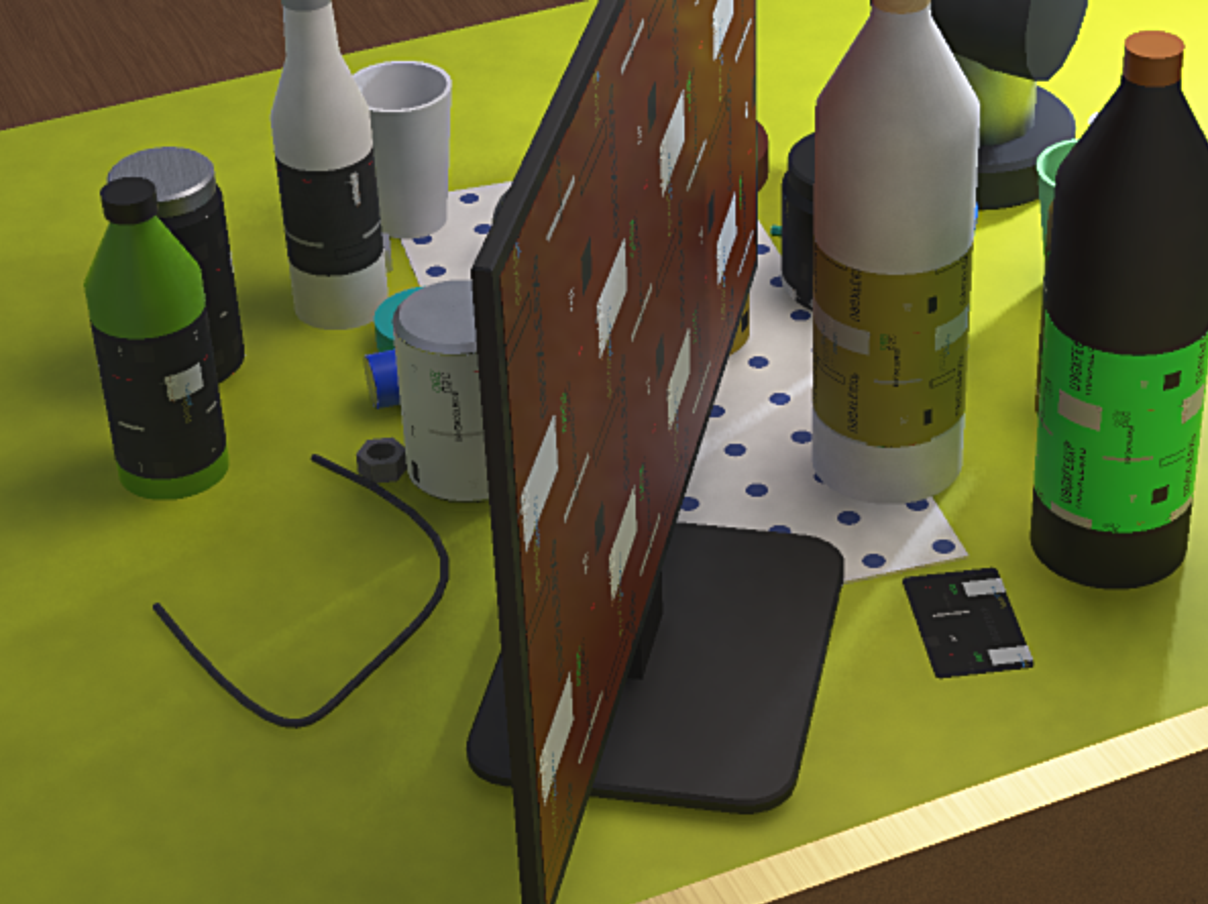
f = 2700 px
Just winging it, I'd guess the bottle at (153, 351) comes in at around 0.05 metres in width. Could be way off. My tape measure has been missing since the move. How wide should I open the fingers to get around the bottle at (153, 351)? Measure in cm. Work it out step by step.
Distance: about 150.7 cm
Opposite edges: (96, 347), (208, 328)
Span in the image = sqrt((208 - 96)^2 + (347 - 328)^2) = 114 px
Physical span = distance * span in the image / focal length = 150.7 * 114 / 2700 = 6.4 cm
